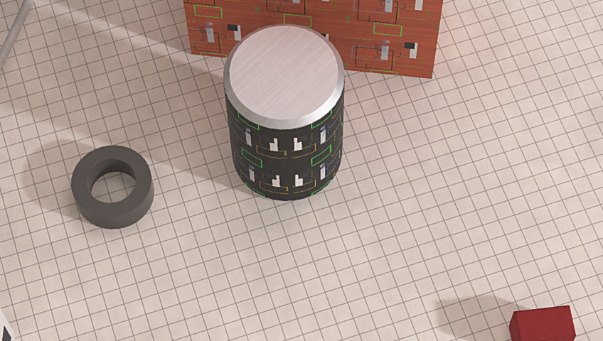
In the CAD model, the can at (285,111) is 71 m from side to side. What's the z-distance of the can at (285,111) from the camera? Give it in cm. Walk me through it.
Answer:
71 m can't be right, so I'll go by the picture.
Physical span: about 7.1 cm
Edge pixels: (227, 112), (343, 112)
Span in pixels = 343 - 227 = 116 px
Focal length: about 1410 px
Depth = focal length * physical span / span in pixels = 1410 * 7.1 / 116 = 86.3 cm
